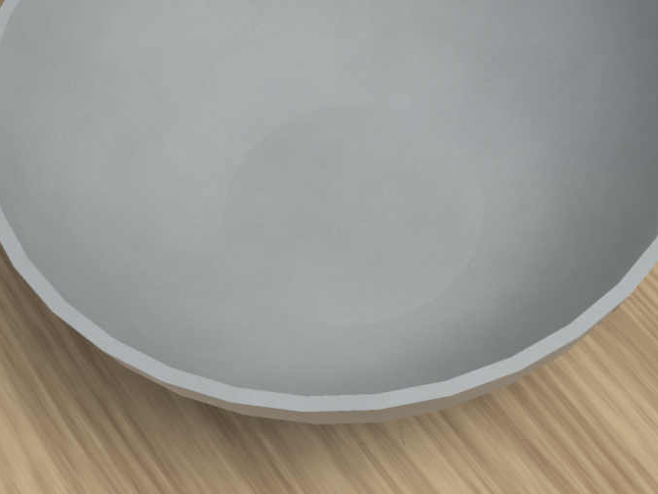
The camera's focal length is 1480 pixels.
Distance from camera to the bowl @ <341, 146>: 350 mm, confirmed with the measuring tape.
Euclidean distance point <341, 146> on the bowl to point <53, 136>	69 mm
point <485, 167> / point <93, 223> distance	91 mm
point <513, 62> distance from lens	346 mm
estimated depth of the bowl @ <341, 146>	350 mm
